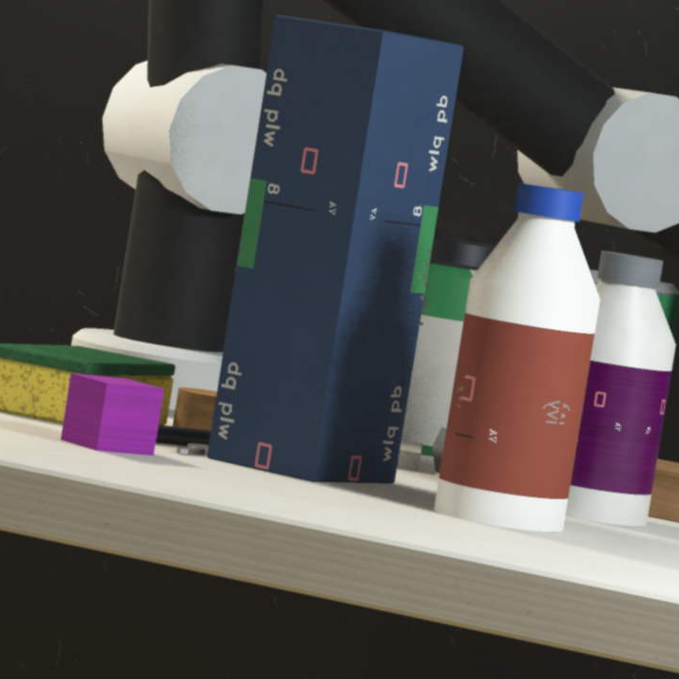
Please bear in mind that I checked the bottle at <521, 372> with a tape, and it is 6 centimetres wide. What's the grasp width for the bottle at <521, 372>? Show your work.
Physical size = 6.0 cm (as stated)
So the width is 6.0 cm.
